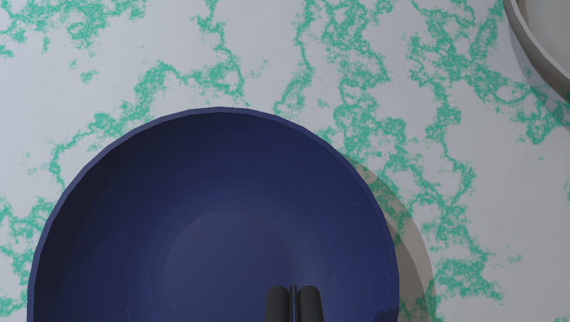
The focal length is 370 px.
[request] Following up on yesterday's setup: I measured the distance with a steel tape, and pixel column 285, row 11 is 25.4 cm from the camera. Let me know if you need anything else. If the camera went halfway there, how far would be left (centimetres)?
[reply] 12.7 cm
